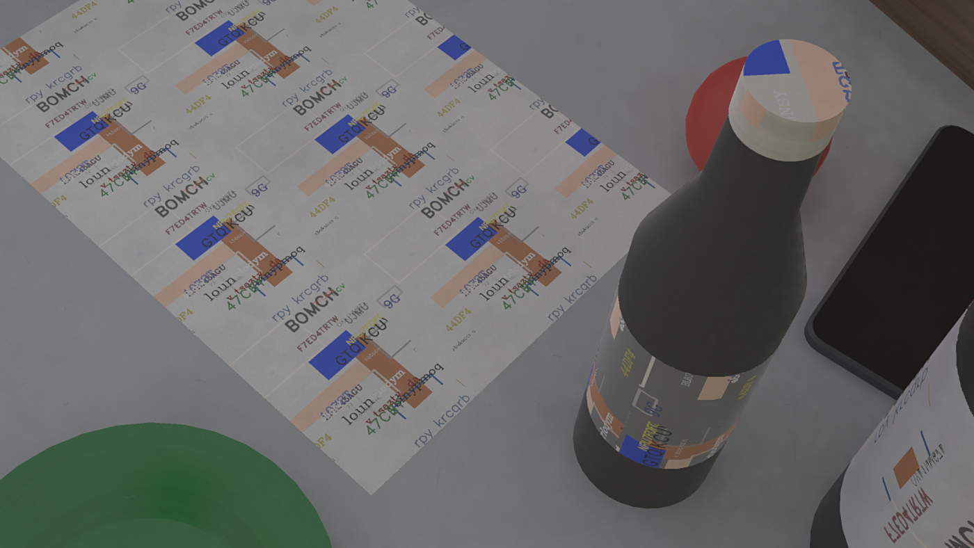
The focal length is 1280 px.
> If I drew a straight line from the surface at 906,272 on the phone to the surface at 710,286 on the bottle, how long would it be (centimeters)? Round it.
My estimate is 23 centimetres.
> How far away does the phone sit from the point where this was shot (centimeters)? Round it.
I'd say 59 centimetres.
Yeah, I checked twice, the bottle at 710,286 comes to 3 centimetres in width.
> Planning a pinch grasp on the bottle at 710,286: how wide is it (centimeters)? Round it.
From what you told me, 3 centimetres.
